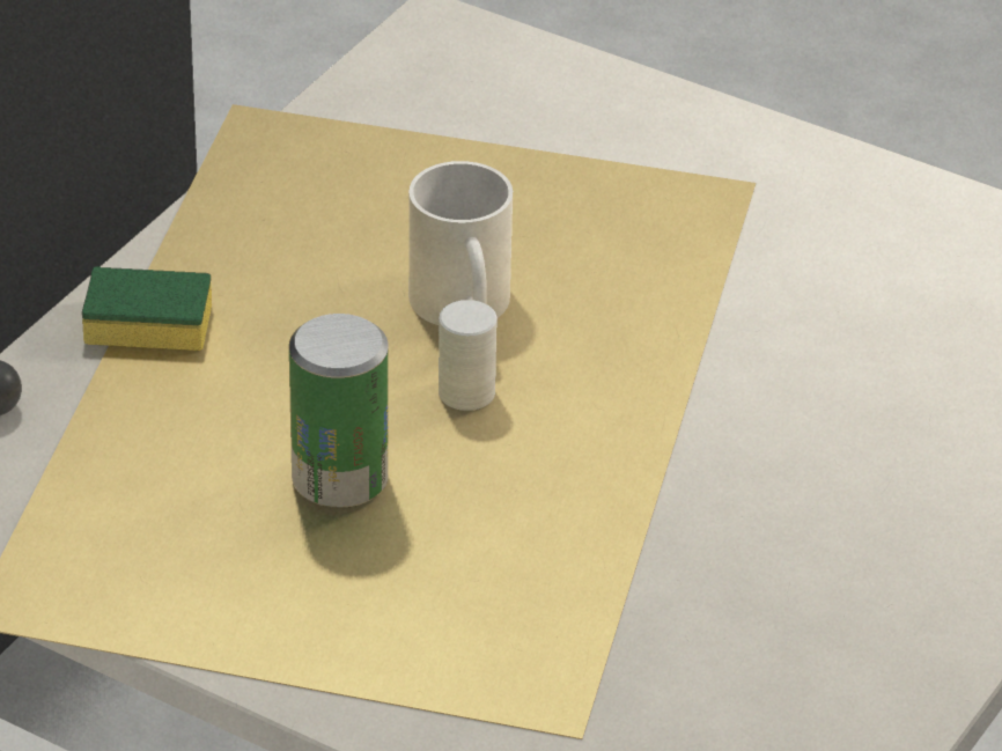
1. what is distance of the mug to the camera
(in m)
The depth is 2.57 m.
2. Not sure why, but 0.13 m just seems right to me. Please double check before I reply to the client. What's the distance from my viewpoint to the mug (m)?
It's roughly 2.57 m from the lens.
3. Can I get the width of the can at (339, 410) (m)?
About 0.06 m across.
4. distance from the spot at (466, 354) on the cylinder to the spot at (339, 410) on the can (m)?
I get 0.14 m.
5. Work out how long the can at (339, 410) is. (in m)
Roughly 0.13 m at its longest.
